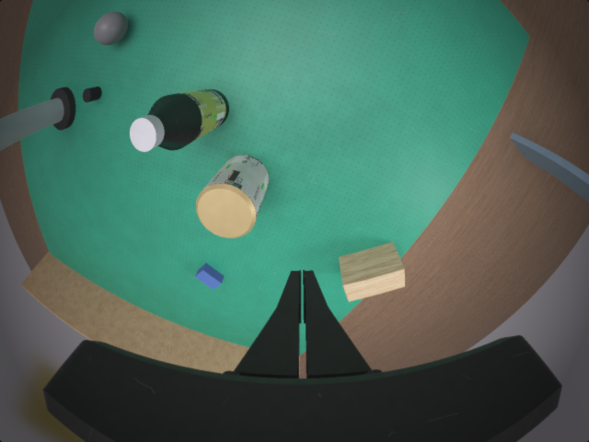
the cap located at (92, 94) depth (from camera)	23.1 centimeters
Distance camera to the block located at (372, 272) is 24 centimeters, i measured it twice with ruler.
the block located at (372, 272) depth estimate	24 centimeters
